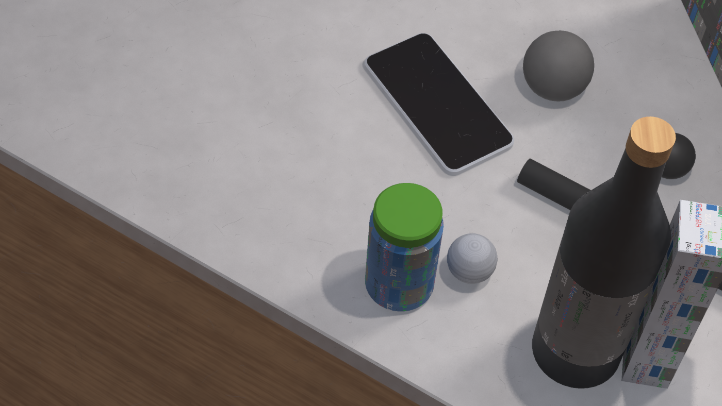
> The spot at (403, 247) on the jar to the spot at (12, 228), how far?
43.3 in
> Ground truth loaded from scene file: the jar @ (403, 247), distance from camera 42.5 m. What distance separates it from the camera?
42.5 m can't be right. It looks like about 42.5 in.
